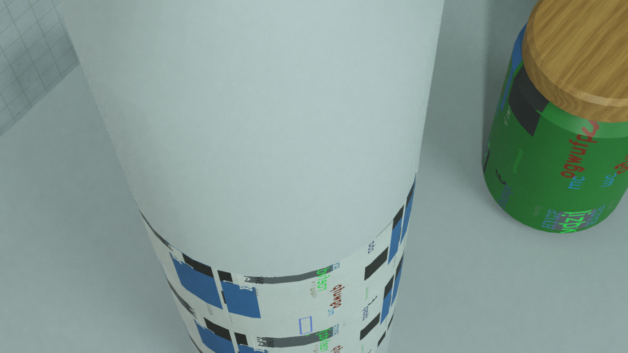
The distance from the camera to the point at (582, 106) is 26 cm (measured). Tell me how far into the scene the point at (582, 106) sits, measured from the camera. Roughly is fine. 26 cm
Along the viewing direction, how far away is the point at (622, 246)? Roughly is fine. 32 cm
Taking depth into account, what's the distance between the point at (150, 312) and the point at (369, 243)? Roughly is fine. 14 cm
